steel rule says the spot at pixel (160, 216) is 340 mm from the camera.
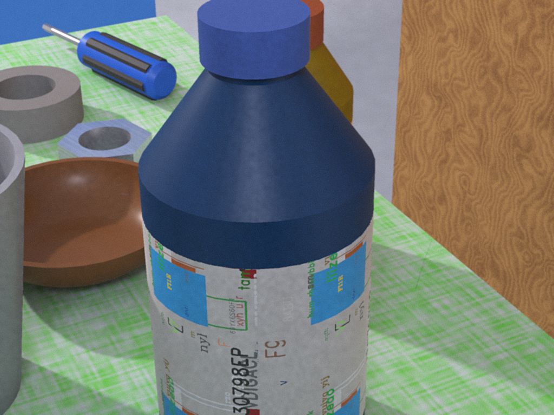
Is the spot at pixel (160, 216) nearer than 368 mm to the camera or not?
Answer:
Yes
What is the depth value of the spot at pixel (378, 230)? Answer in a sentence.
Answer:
Seen from the camera, the spot at pixel (378, 230) lies at a depth of 550 mm.
